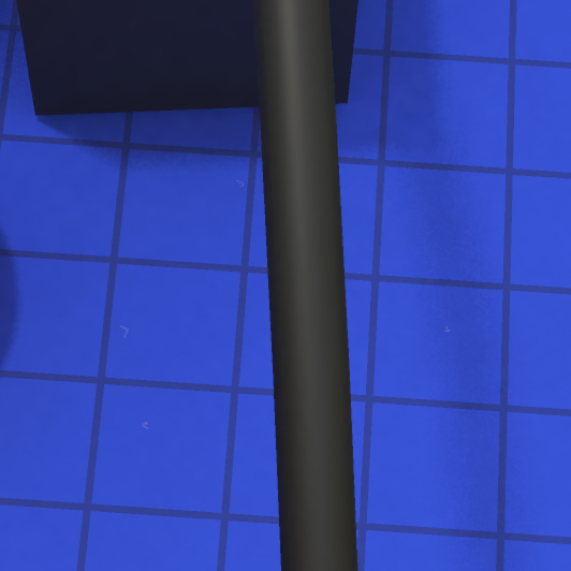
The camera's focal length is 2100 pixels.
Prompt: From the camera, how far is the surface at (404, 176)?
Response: 0.509 m

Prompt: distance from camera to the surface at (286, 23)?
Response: 0.254 m

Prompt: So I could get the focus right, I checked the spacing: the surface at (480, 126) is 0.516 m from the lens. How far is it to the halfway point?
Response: 0.258 m

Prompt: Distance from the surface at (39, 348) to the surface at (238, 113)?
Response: 0.078 m

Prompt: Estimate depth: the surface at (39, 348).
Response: 0.487 m

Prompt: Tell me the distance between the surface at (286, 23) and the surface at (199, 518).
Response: 0.233 m

